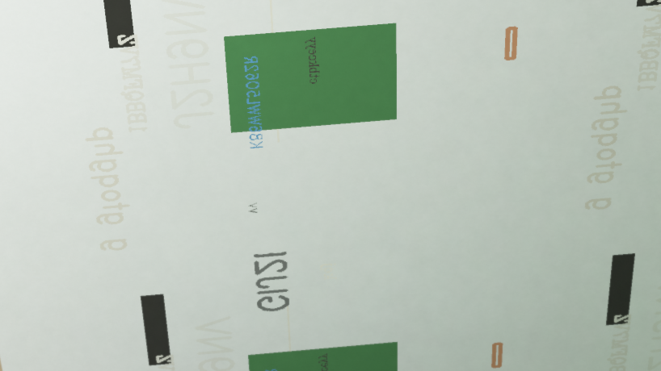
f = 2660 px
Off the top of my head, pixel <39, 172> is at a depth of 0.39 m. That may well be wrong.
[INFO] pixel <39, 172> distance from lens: 0.41 m
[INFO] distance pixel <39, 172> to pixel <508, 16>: 0.08 m
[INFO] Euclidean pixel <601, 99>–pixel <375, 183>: 0.04 m
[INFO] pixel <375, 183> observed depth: 0.42 m
